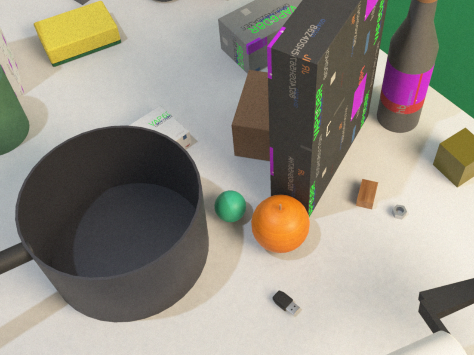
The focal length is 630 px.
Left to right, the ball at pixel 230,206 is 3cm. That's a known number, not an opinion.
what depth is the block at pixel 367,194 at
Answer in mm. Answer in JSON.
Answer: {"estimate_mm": 626}
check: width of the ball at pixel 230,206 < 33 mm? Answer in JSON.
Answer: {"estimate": true}
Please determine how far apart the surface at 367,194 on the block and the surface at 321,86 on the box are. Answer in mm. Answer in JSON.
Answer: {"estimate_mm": 180}
